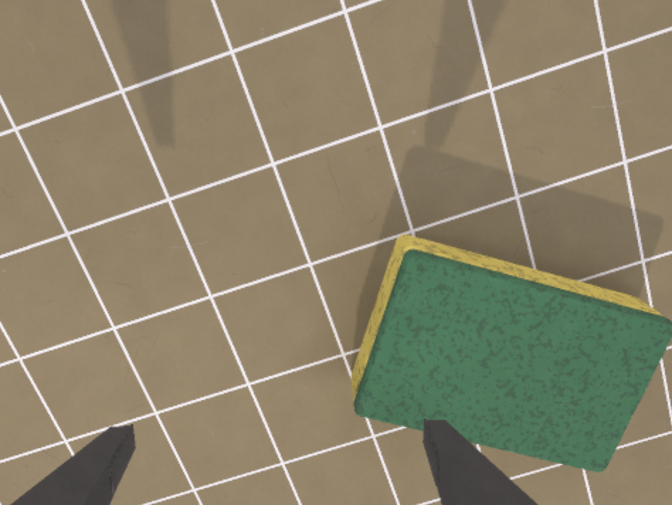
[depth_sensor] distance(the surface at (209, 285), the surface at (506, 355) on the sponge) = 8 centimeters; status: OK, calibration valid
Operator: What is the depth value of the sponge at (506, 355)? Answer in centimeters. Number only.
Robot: 14
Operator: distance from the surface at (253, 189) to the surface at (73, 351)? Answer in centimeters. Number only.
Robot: 7
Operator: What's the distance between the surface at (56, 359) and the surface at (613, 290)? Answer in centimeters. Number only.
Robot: 16
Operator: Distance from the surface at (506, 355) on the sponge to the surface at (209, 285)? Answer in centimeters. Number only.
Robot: 8
